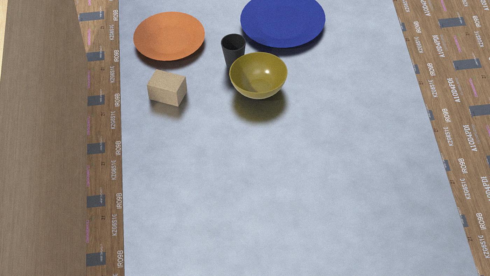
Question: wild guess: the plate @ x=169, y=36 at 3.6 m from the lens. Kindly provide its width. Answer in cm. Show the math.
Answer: Depth ≈ 285.4 cm
Opposite edges: (133, 36), (204, 36)
Size in the image = 204 - 133 = 71 px
Focal length ≈ 950 px
Actual size = depth · size in the image / focal length = 285.4 · 71 / 950 = 21.3 cm
